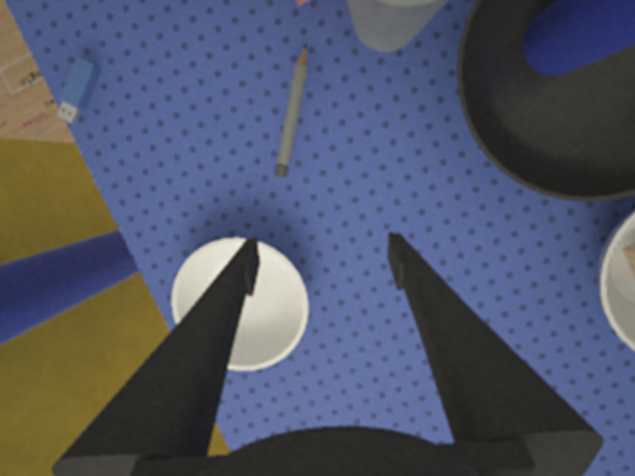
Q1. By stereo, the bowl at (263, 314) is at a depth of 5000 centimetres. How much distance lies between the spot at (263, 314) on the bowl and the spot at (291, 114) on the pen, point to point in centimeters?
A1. 15 centimetres

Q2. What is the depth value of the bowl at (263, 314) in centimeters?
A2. Roughly 26.9 centimetres. The 5000 centimetres figure must have the wrong number or unit.

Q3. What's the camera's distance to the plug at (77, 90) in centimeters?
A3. 23.7 centimetres

